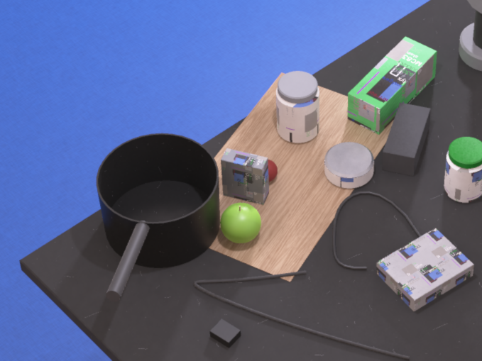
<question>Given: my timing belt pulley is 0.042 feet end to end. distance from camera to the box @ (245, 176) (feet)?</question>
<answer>~8.5 feet.</answer>
